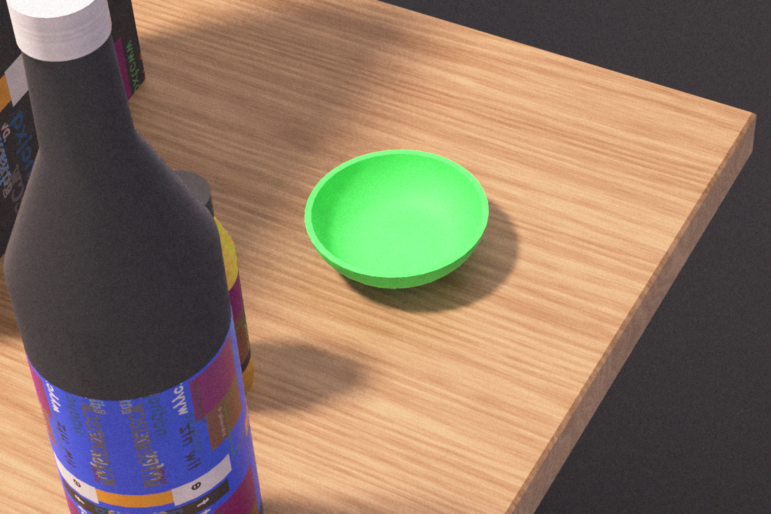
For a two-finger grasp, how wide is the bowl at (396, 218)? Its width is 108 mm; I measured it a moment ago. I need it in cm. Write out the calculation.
Real span = 10.8 cm (given)
No estimate is needed, so the answer is 10.8 cm.
